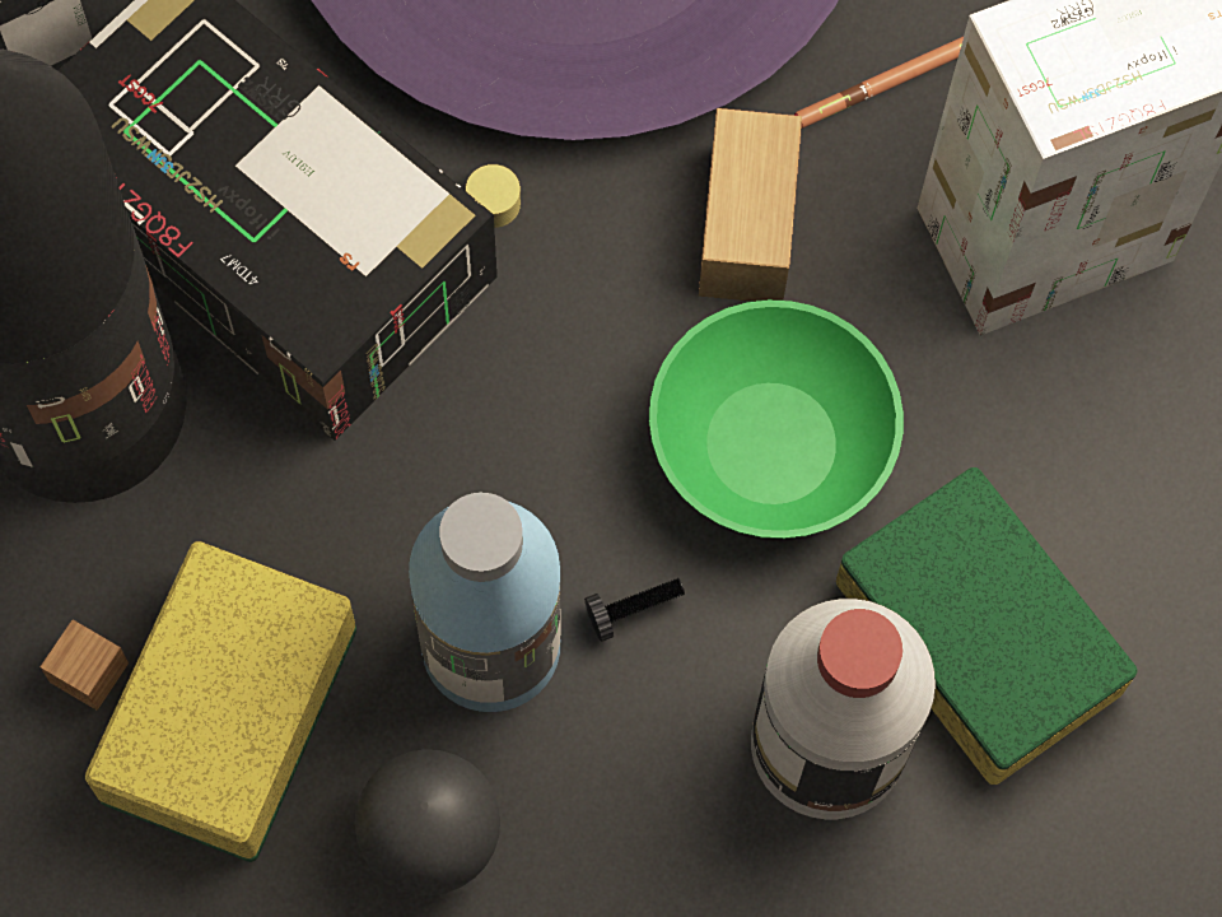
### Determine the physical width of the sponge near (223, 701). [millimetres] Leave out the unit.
74

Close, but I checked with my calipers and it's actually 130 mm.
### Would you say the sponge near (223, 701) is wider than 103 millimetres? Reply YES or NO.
YES

